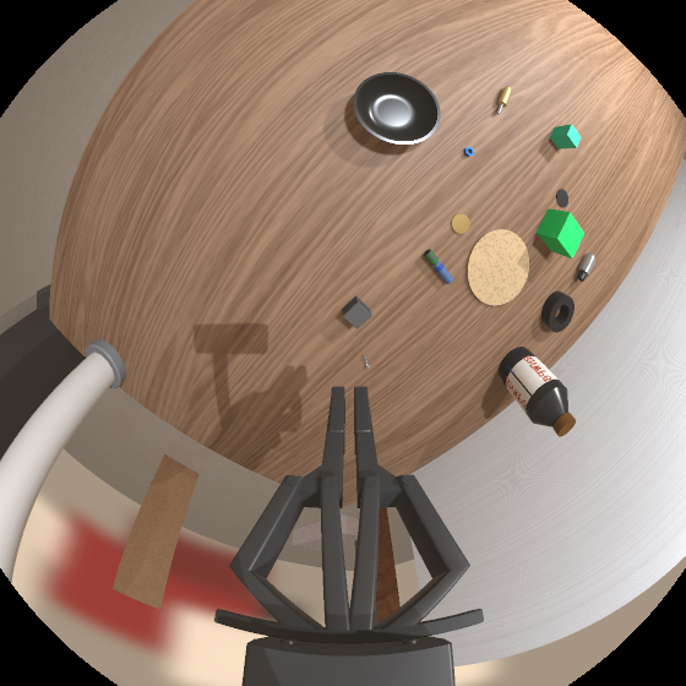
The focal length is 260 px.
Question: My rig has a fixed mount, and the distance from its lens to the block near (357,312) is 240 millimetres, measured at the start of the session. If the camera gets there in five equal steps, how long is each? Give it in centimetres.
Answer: 4.8 centimeters

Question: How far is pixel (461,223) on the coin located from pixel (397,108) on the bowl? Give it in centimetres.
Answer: roughly 12.8 centimeters

